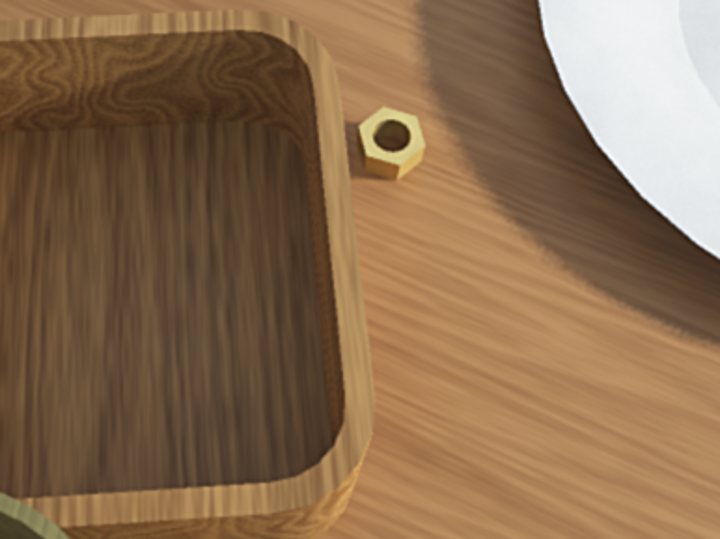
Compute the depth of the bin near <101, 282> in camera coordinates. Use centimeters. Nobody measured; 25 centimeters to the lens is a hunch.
About 33.3 centimeters.
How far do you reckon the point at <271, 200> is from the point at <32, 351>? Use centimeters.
About 8.8 centimeters.
